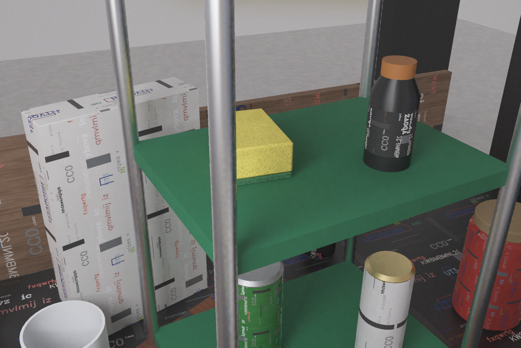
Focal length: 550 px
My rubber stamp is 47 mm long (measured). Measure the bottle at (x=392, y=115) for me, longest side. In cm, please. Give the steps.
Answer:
Depth ≈ 49.3 cm
Edge pixels: (384, 171), (400, 55)
Apparent size = √((400 - 384)² + (171 - 55)²) = 117 px
Physical size = depth · apparent size / focal length = 49.3 · 117 / 550 = 10.5 cm
